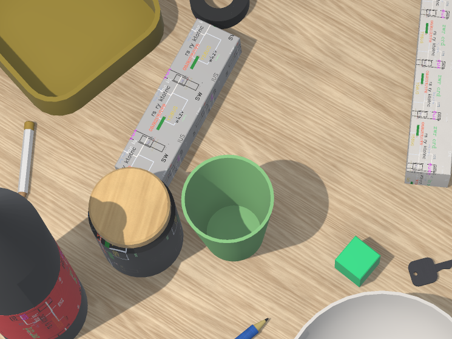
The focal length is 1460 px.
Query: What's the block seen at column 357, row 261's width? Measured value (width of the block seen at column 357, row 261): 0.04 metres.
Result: 0.04 metres
